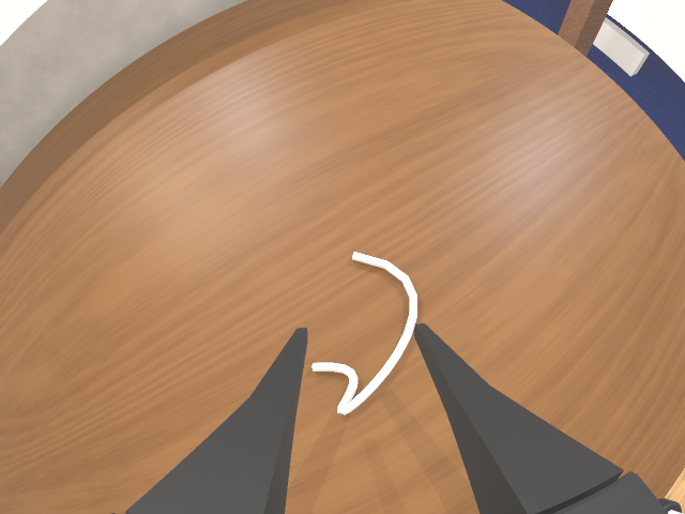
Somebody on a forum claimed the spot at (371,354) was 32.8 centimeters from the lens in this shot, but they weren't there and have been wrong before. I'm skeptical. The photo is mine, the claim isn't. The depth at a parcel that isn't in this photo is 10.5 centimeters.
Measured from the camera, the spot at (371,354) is 19.2 centimeters away.
